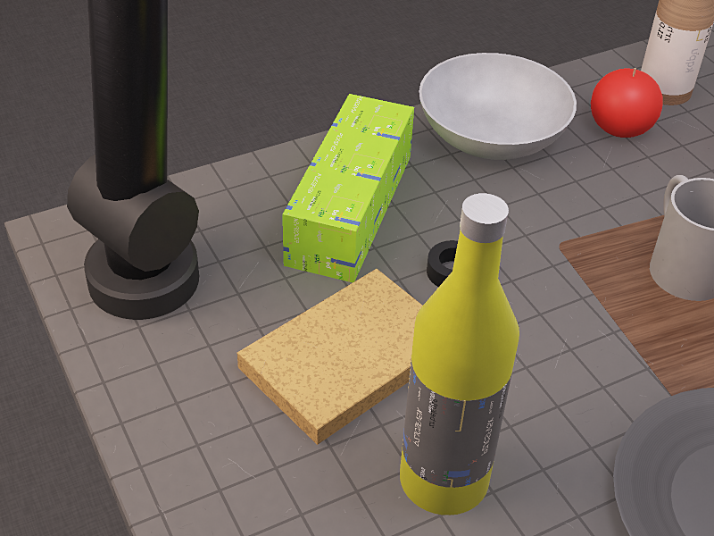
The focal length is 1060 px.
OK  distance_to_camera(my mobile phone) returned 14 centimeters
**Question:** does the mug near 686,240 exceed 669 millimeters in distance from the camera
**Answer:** Yes.

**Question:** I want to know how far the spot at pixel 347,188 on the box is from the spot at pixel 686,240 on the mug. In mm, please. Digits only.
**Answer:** 332

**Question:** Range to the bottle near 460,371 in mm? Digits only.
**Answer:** 743

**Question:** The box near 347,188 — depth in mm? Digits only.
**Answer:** 1053

